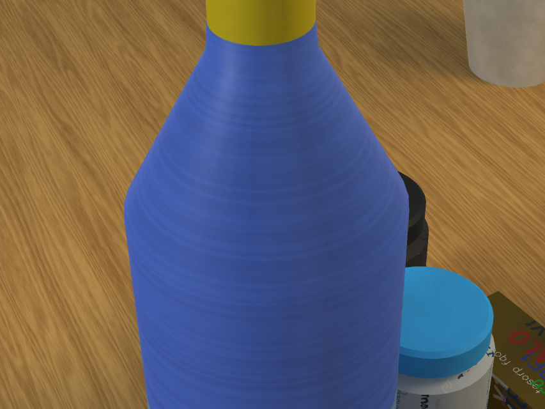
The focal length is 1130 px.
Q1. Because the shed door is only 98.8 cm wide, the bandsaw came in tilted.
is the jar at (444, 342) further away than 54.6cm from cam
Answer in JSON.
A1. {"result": false}

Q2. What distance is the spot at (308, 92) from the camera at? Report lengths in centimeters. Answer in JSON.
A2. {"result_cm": 30.8}

